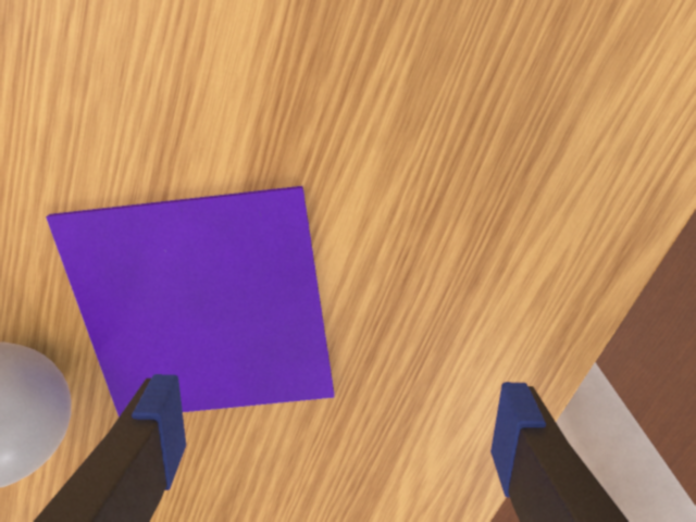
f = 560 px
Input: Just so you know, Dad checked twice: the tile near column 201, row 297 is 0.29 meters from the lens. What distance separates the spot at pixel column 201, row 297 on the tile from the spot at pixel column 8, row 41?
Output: Straight line: 0.142 meters.
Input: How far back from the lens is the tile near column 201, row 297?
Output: 0.29 meters from the camera.
